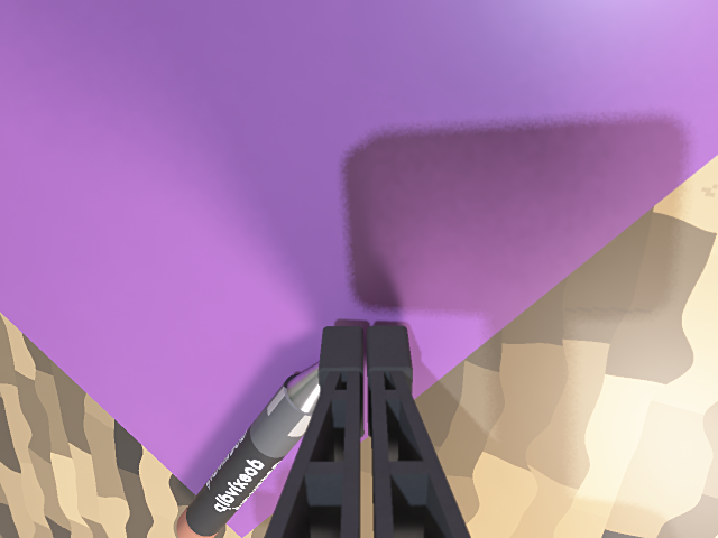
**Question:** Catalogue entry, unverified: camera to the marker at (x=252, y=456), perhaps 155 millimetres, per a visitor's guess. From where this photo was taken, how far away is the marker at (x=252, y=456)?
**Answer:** 139 millimetres

